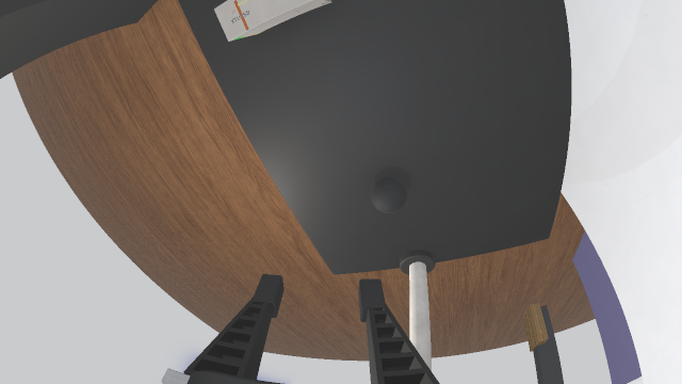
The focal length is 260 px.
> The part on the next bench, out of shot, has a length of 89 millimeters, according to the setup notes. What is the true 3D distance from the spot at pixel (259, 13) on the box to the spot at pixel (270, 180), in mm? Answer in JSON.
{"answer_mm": 1489}
